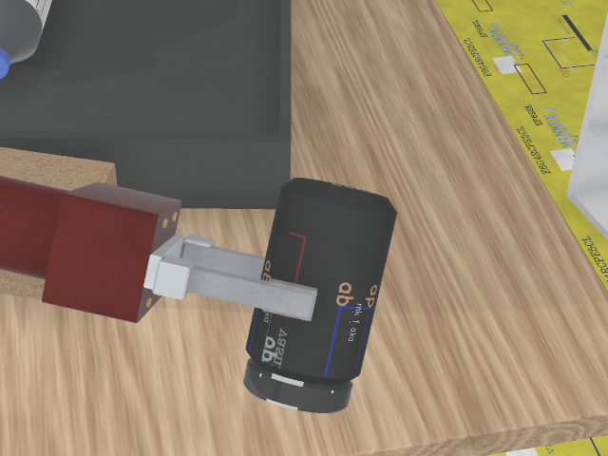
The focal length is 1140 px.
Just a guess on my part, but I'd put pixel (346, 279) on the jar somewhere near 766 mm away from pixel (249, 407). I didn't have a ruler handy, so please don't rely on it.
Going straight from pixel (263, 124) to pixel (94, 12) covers 275 mm.
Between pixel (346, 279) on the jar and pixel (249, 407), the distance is 293 mm.
